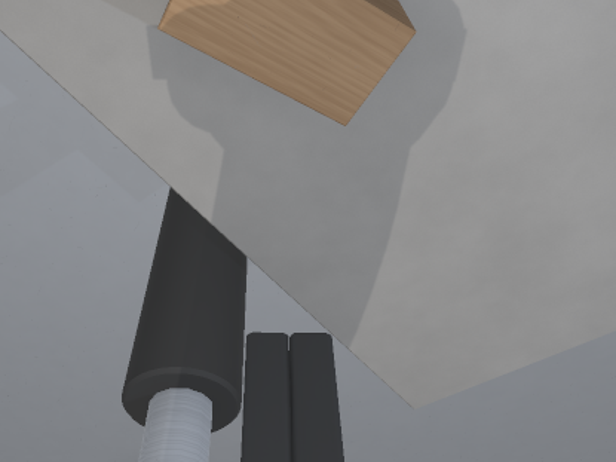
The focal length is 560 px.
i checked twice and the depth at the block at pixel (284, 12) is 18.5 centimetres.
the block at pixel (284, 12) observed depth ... 18.5 centimetres
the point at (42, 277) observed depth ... 123.1 centimetres
